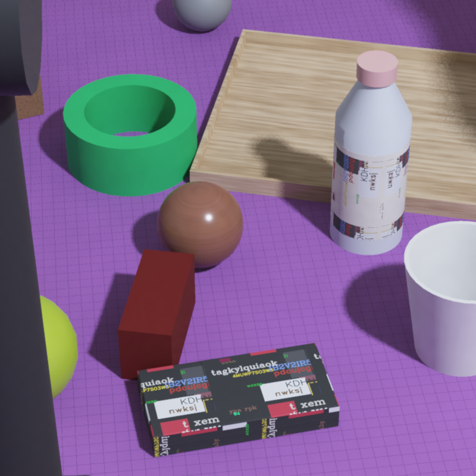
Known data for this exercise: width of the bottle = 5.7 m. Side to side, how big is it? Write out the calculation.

5.7 m can't be right, so I'll go by the picture.
Distance from the camera ≈ 110.9 cm
Edges: (333, 149), (409, 155)
Size in the image = √((409 − 333)² + (155 − 149)²) = 76 px
Focal length ≈ 1470 px
True size = distance from the camera × size in the image ÷ focal length = 110.9 × 76 ÷ 1470 = 5.7 cm
